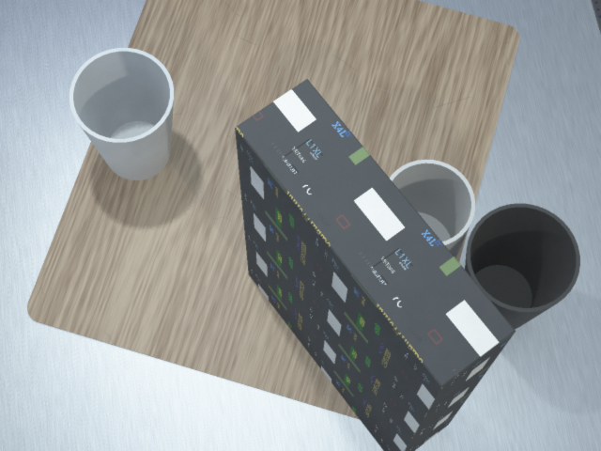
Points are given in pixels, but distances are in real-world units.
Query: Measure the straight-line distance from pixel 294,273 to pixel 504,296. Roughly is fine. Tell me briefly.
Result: roughly 24 centimeters
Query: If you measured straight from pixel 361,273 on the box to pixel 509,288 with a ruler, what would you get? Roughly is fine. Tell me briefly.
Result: Close to 34 centimeters.
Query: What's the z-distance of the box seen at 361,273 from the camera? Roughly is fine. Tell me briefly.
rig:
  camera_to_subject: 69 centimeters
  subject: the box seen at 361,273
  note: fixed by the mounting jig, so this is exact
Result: Based on your figure, 69 centimeters.
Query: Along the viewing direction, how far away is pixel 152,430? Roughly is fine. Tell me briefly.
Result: Depth: 96 centimeters.
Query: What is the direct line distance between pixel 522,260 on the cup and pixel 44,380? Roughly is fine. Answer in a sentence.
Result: I get 39 centimeters.
